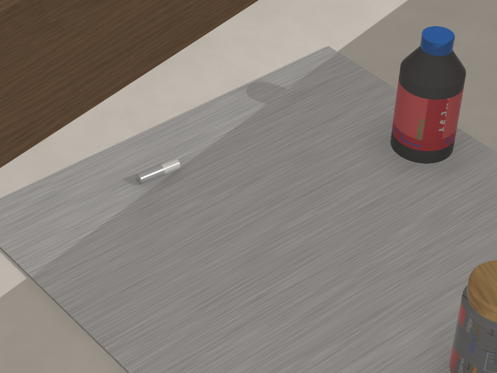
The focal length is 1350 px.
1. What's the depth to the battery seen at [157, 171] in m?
~1.26 metres
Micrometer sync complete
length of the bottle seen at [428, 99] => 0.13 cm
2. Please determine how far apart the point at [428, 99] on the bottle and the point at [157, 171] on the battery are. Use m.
~0.26 metres
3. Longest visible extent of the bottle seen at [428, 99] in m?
Roughly 0.13 metres. The 0.13 cm figure must have the wrong number or unit.
